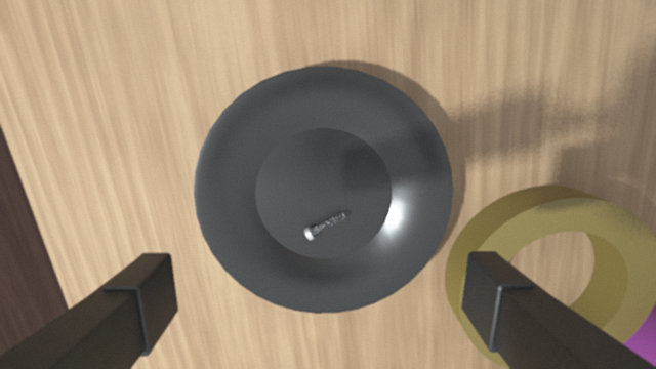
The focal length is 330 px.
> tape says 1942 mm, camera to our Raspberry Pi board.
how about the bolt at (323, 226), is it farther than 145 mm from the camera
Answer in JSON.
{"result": true}
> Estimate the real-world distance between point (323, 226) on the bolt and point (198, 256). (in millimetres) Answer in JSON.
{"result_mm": 82}
